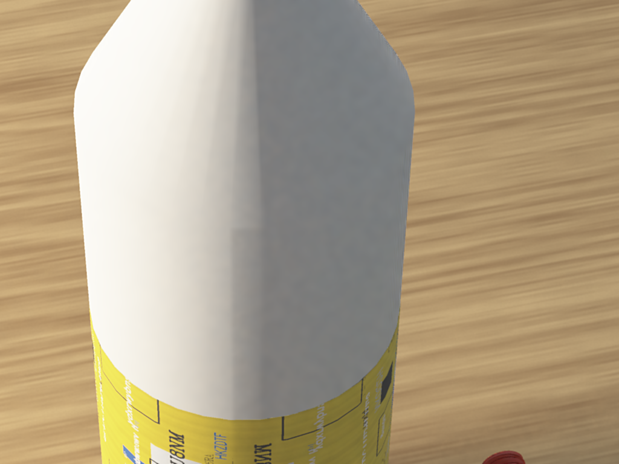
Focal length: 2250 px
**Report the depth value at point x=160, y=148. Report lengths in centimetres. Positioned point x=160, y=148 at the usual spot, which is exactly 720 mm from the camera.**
72 cm

